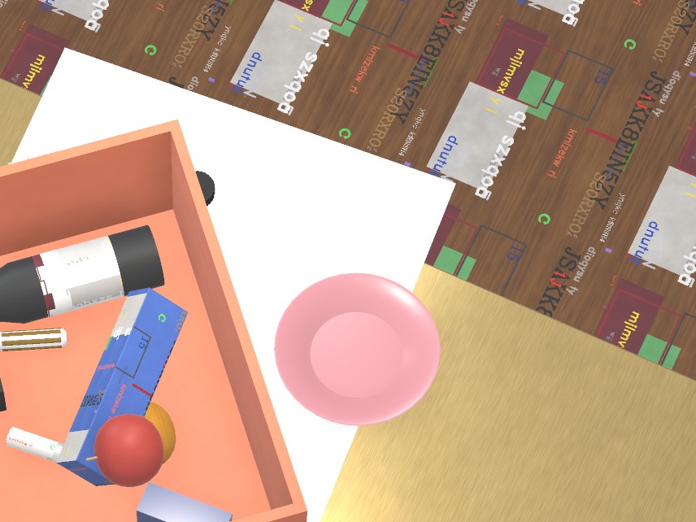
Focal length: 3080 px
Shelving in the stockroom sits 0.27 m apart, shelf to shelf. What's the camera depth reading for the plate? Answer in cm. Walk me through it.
Real size ≈ 15.5 cm
Endpoints: (275, 343), (439, 355)
Size in the image = √((439 − 275)² + (355 − 343)²) = 164 px
Distance = focal length × real size / size in the image = 3080 × 15.5 / 164 = 291.1 cm
